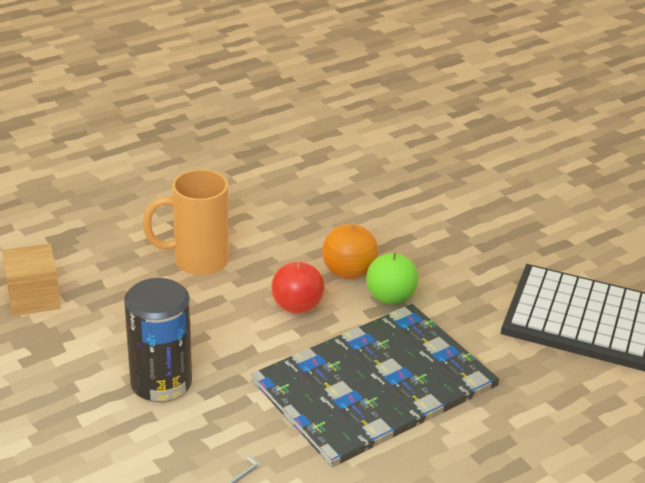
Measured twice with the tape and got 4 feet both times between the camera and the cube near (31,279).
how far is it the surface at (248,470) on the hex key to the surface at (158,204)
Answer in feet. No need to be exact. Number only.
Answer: 1
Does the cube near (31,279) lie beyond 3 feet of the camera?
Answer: yep
